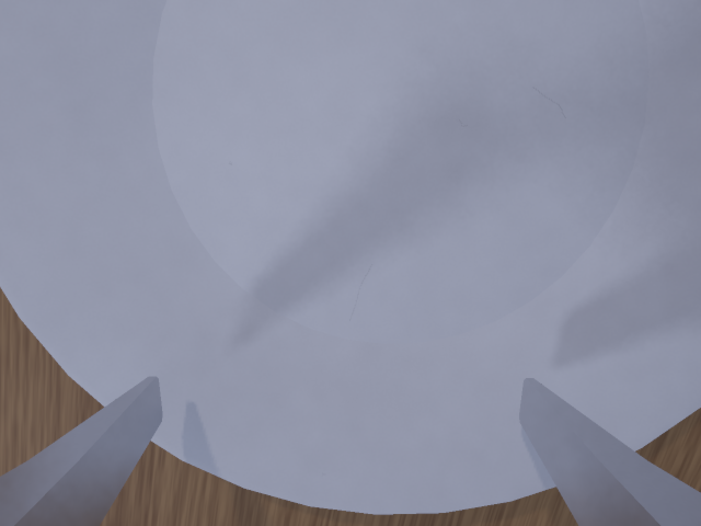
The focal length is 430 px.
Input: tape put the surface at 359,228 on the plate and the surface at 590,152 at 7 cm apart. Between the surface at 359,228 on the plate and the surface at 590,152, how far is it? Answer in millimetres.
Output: 70
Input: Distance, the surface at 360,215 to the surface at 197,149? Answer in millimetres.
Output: 51
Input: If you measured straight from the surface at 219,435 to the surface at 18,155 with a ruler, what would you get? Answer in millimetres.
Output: 98
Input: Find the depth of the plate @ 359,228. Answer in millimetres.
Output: 131
